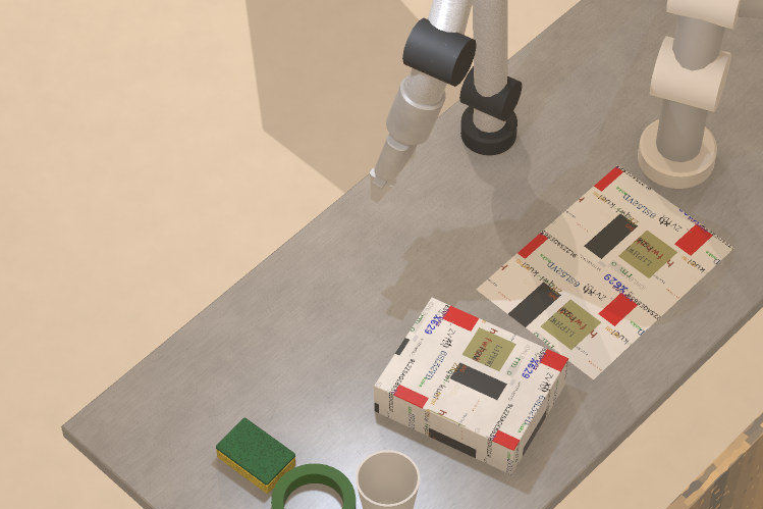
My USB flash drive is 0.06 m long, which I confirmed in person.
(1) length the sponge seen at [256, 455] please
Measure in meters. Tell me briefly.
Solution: Probably 0.09 m.
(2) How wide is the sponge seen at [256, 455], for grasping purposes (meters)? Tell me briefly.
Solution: It measures about 0.06 m.
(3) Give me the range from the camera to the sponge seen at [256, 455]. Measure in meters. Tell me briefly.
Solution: It's roughly 2.71 m from the lens.
